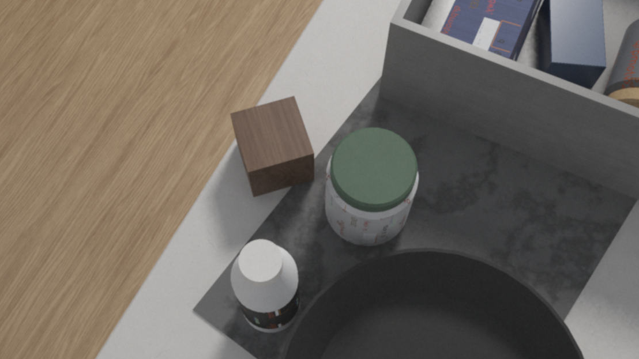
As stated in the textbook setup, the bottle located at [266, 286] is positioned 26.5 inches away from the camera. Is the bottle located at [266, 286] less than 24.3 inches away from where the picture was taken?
no
